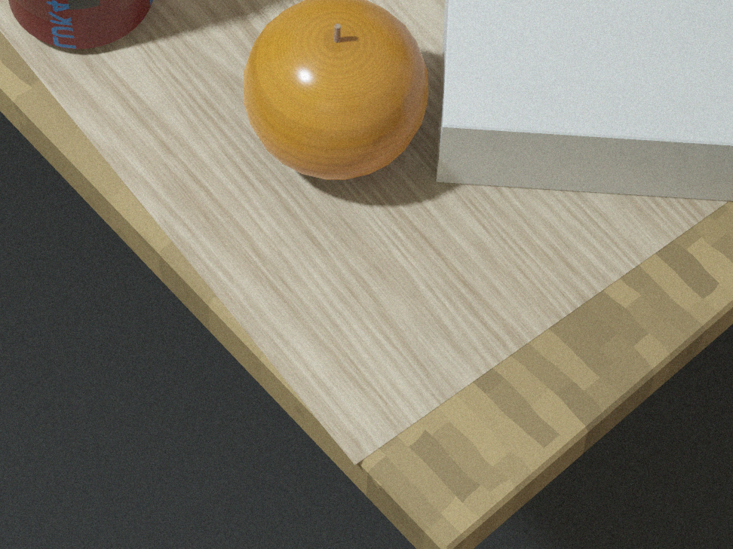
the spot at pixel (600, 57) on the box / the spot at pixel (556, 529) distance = 715 mm.
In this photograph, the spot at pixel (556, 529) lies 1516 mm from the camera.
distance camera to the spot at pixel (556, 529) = 1516 mm.
